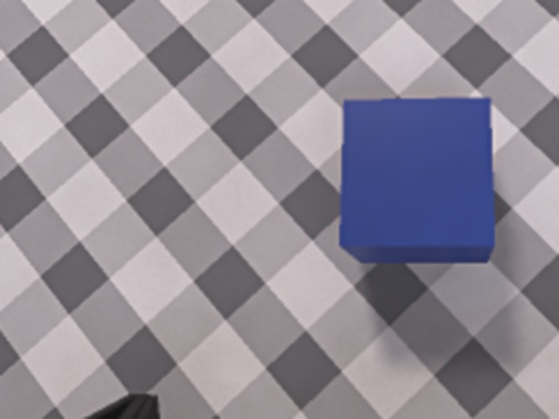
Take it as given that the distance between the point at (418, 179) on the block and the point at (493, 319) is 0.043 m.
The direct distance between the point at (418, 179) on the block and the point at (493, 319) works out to 0.043 m.
